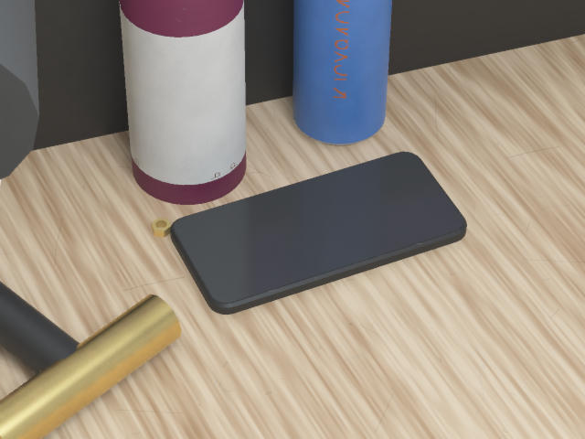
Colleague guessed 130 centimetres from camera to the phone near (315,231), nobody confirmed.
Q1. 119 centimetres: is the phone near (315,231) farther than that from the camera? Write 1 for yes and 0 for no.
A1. 0

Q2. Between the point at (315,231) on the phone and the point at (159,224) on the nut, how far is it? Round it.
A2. 8 centimetres

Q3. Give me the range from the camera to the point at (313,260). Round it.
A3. 93 centimetres

